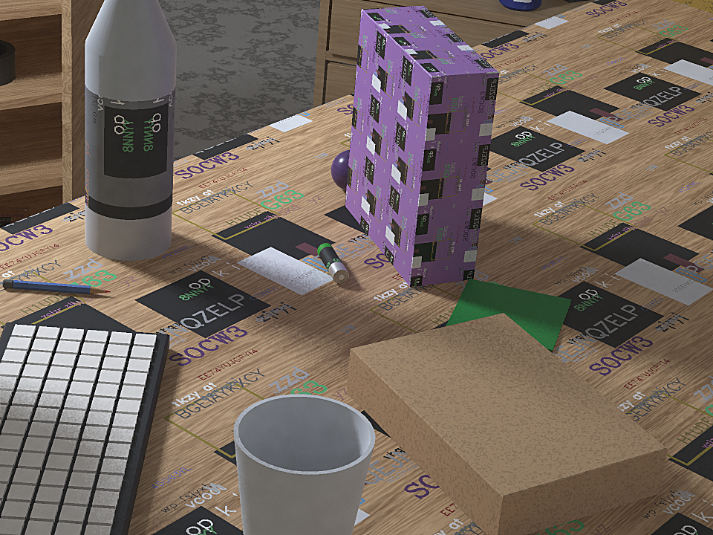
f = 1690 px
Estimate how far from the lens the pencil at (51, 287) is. about 140.6 cm
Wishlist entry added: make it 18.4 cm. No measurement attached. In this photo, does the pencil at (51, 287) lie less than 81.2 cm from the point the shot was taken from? no
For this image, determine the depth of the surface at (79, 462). about 117.1 cm
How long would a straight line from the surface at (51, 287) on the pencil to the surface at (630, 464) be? about 51.2 cm
